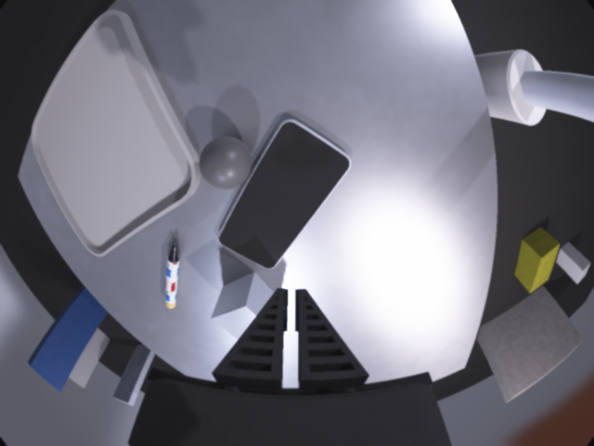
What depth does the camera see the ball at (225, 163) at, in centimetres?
roughly 16.1 cm

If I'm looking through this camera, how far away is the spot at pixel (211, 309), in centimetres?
roughly 31 cm

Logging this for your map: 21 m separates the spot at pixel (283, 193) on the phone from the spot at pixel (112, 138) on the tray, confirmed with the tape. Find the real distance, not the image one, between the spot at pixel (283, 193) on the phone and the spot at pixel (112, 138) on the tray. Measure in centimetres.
21 m can't be right. It looks like about 20.9 cm.

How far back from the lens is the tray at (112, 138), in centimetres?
roughly 18.5 cm

